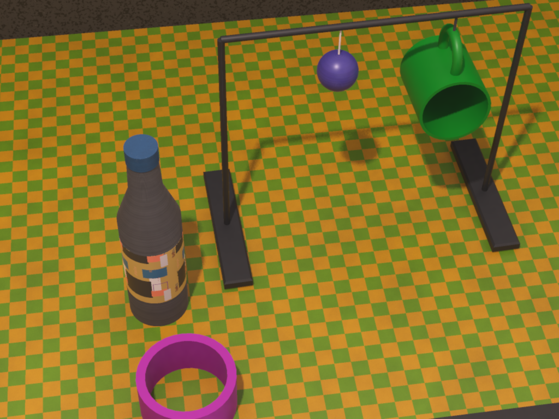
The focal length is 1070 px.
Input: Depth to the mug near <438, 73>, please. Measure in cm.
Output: Roughly 102.2 cm.
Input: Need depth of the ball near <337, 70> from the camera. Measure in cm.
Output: Roughly 99.6 cm.
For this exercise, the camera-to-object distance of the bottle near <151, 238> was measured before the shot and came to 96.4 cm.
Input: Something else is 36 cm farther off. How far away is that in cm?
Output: 132.4 cm.
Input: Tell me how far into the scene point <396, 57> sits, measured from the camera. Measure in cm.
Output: Roughly 133.5 cm.
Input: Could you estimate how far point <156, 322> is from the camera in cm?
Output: Roughly 106.3 cm.
